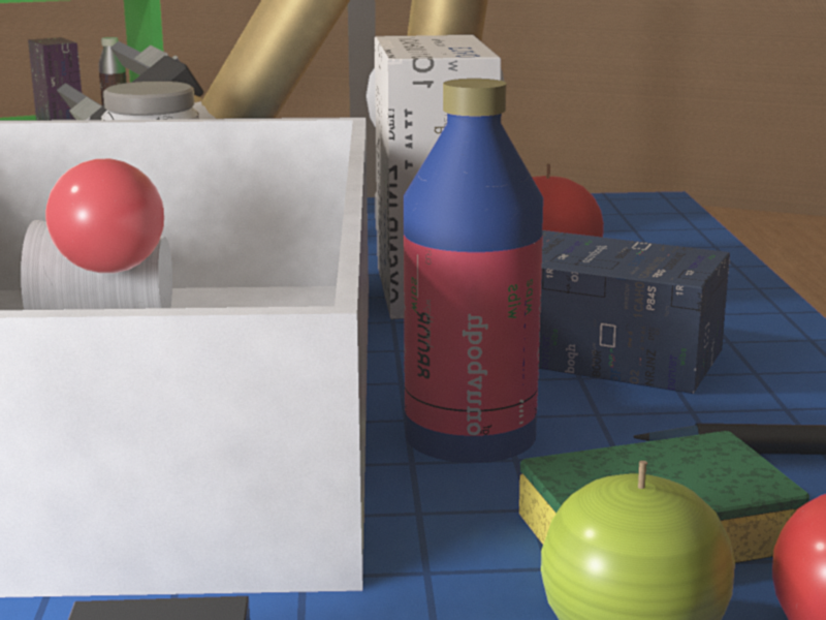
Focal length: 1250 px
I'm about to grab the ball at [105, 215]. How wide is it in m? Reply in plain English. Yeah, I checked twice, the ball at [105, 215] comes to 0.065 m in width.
0.065 m wide.

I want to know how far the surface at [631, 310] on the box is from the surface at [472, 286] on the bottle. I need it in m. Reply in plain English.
Straight line: 0.147 m.

